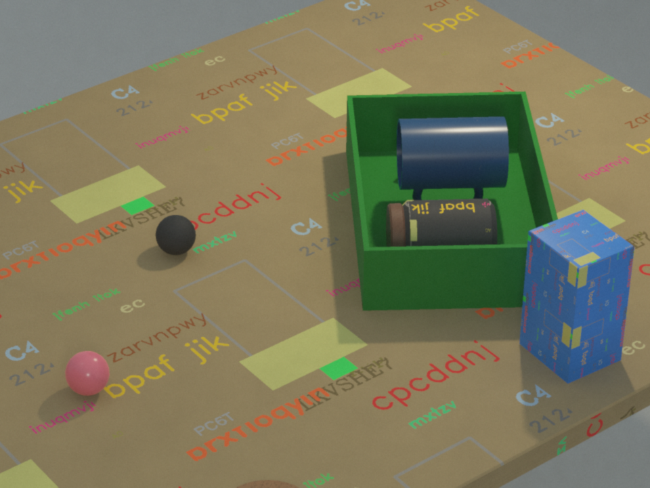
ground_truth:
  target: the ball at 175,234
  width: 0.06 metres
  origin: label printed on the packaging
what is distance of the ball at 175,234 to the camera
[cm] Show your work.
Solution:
True size = 6.0 cm (from the question)
Opposite edges: (156, 234), (195, 234)
Size in pixels = 195 - 156 = 39 px
Focal length ≈ 1980 px
Distance from the camera = focal length · true size / size in pixels = 1980 · 6.0 / 39 = 304.6 cm
